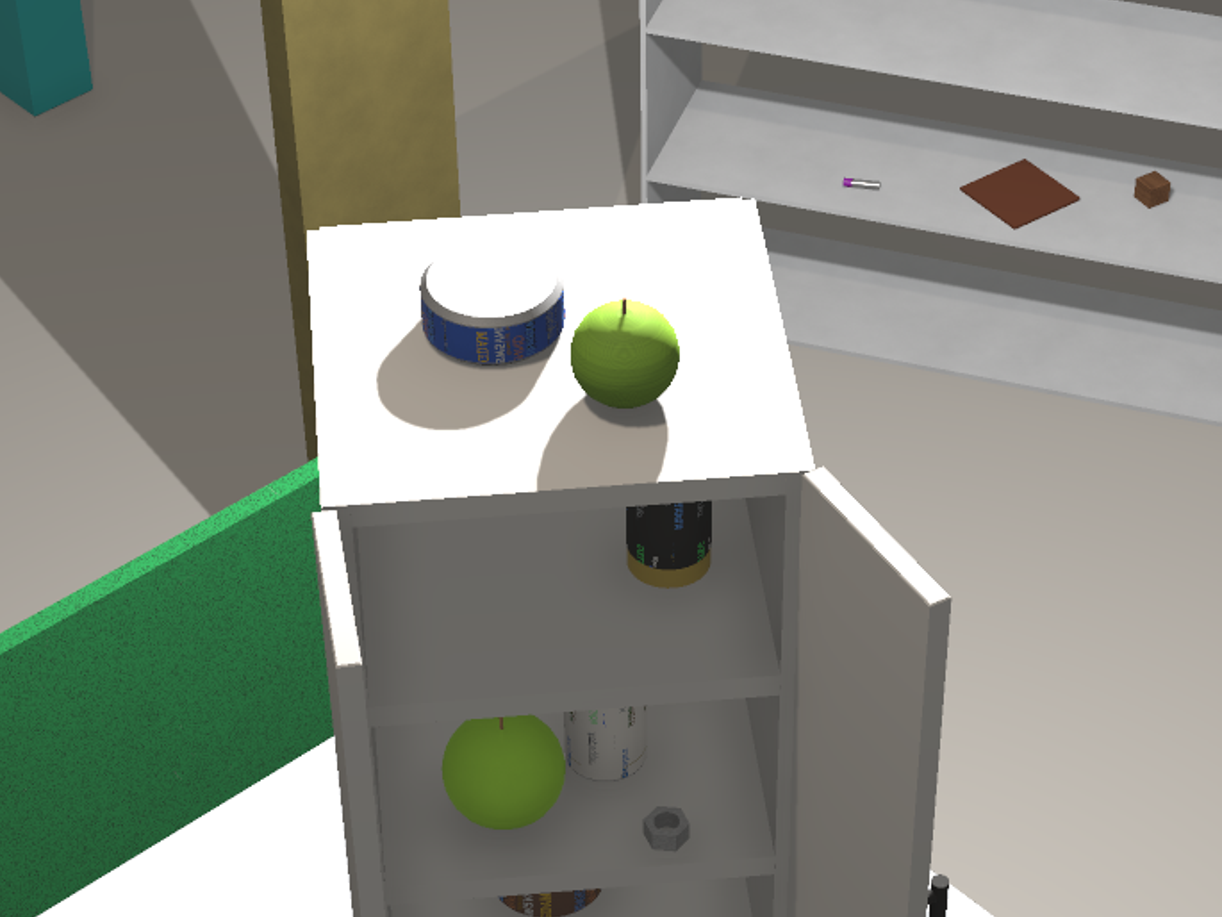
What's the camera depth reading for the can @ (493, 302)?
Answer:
That's 1.89 meters.
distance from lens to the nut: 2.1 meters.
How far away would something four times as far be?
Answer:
Going by the figure you gave, it's 8.4 meters.
